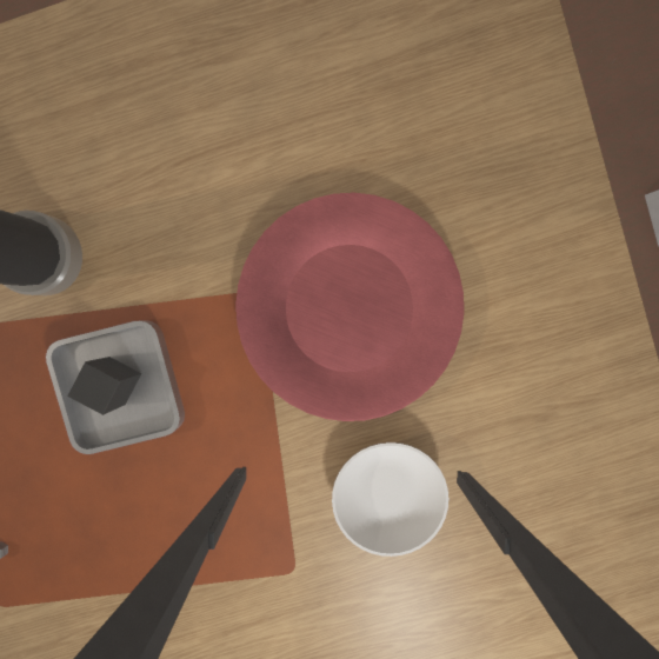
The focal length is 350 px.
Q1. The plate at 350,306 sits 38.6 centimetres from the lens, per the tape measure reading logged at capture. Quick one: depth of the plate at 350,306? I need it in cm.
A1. 38.6 centimetres

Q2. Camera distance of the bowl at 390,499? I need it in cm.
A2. 39.8 centimetres

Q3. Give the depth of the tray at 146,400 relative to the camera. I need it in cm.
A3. 39.4 centimetres

